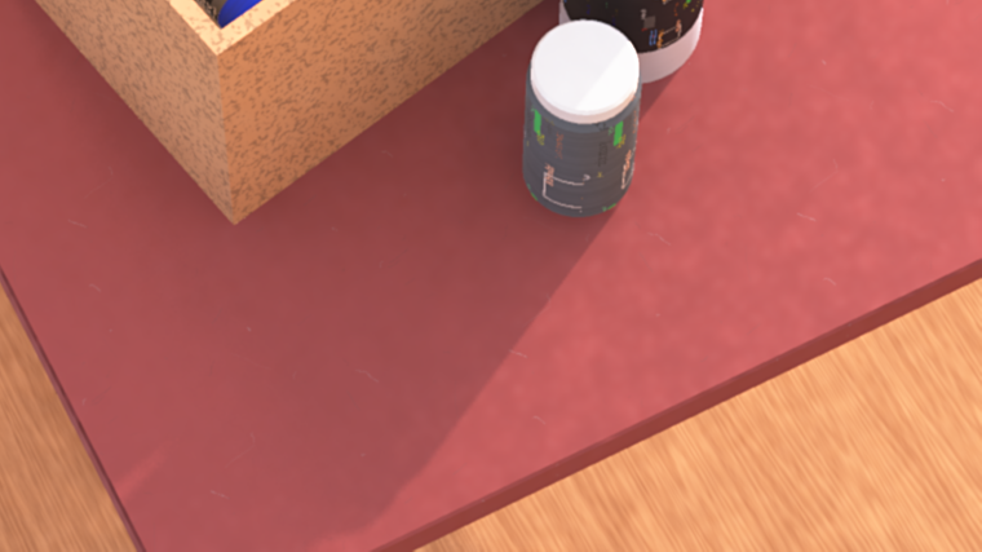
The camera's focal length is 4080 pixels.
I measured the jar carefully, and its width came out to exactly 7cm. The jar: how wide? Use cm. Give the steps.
Real size = 7.0 cm (your figure)
Answer: 7.0 cm
